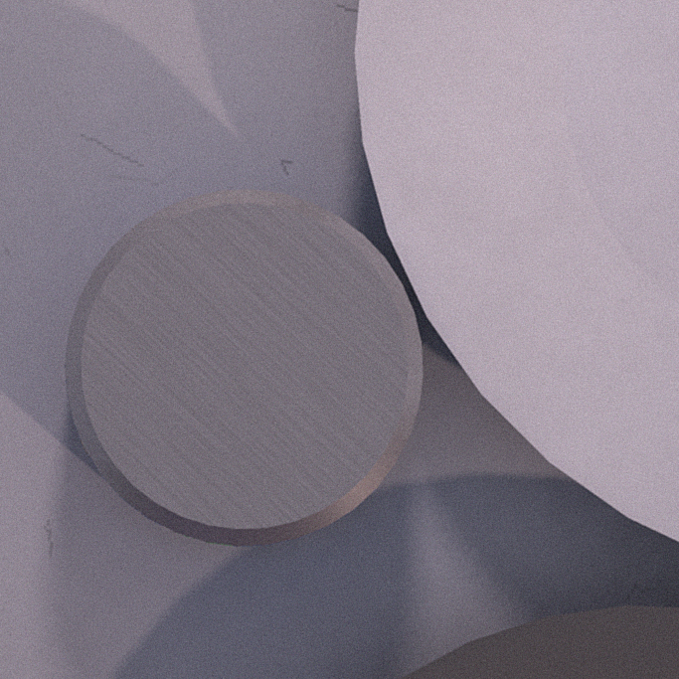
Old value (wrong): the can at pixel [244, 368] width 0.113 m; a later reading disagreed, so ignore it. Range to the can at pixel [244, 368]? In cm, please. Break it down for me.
Physical span: about 8.4 cm
Endpoints: (74, 313), (413, 422)
Apparent span = sqrt((413 - 74)^2 + (422 - 313)^2) = 356 px
Focal length: about 1790 px
Distance = focal length * physical span / apparent span = 1790 * 8.4 / 356 = 42.2 cm
